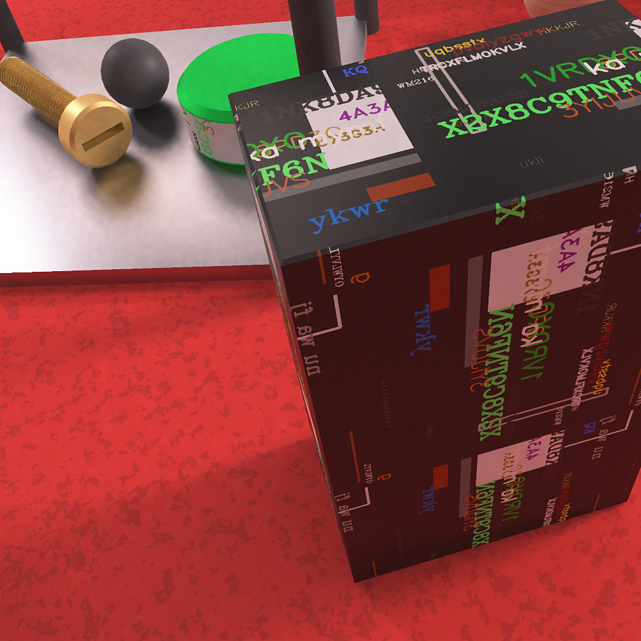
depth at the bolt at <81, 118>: 39 cm
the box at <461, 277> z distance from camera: 15.4 cm
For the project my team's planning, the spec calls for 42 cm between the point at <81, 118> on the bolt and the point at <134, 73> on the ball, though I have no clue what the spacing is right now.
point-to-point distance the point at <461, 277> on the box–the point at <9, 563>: 21.6 cm
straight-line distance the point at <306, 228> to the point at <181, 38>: 41.3 cm
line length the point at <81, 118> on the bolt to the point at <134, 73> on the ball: 5.3 cm
